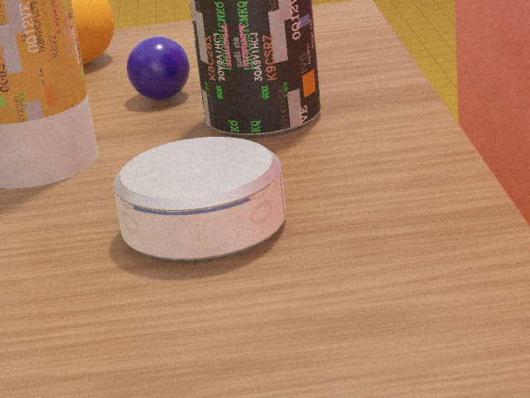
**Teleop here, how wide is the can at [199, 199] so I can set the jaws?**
About 0.083 metres.

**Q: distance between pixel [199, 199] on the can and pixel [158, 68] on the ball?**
About 0.233 metres.

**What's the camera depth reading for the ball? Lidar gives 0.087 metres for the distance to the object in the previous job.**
About 0.745 metres.

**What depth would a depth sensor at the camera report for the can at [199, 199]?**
About 0.532 metres.

